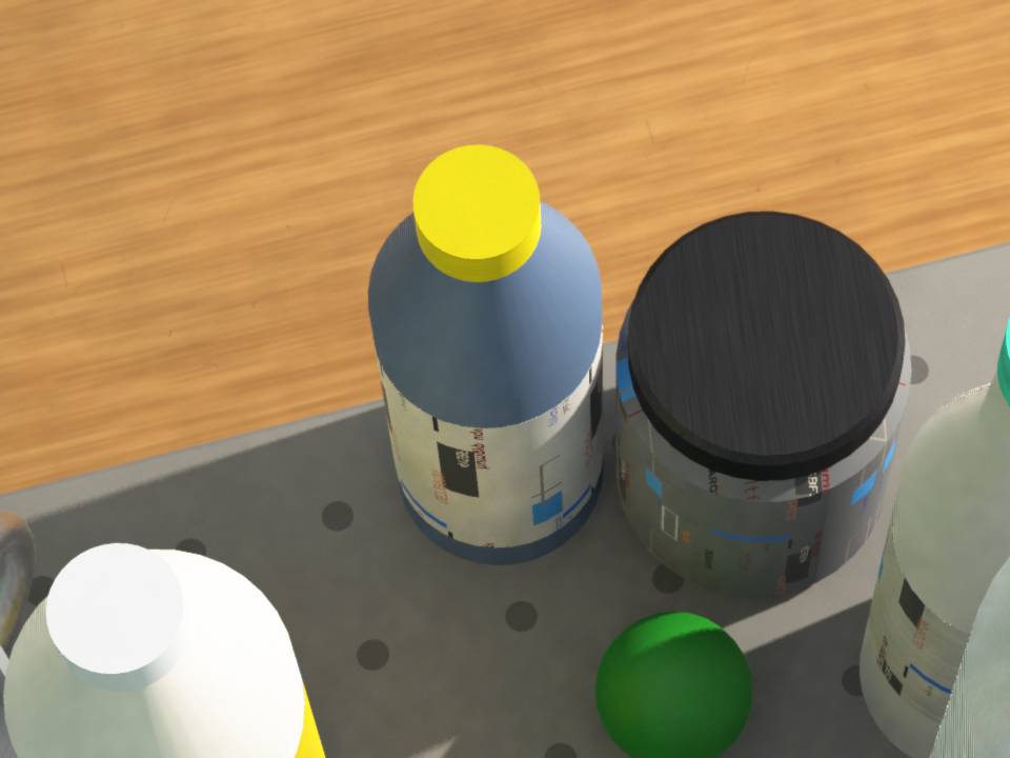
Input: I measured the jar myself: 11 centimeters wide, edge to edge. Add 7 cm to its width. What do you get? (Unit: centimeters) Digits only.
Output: 18
